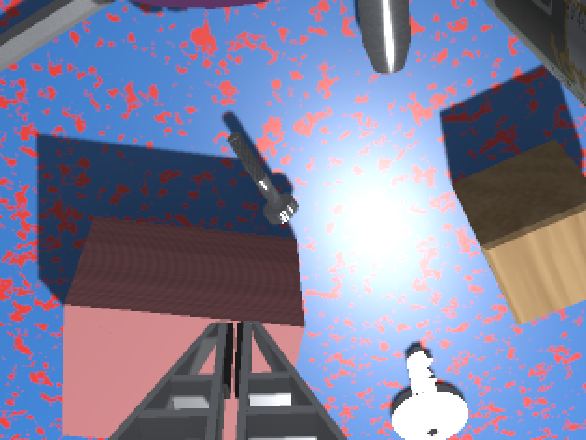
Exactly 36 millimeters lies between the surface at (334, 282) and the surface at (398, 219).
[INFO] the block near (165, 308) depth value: 207 millimeters.
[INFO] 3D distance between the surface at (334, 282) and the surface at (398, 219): 36 millimeters.
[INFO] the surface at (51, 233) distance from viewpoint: 240 millimeters.
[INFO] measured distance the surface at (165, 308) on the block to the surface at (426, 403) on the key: 140 millimeters.
